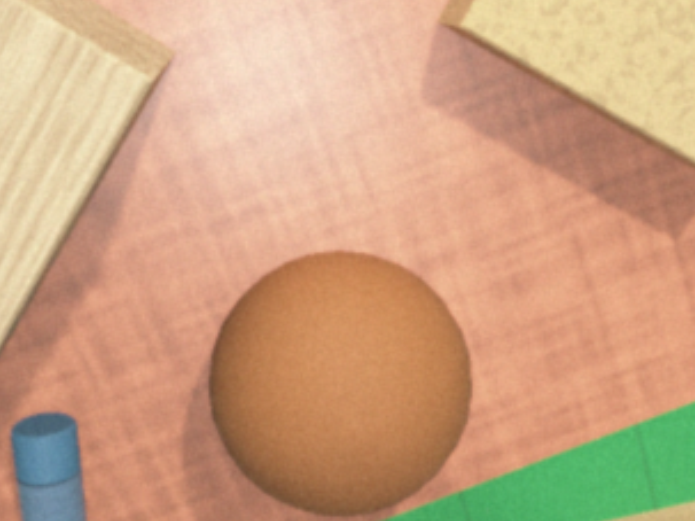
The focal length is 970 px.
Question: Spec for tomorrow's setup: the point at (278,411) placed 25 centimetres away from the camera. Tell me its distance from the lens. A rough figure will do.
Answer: 21 centimetres

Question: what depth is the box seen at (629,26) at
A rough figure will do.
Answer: 22 centimetres

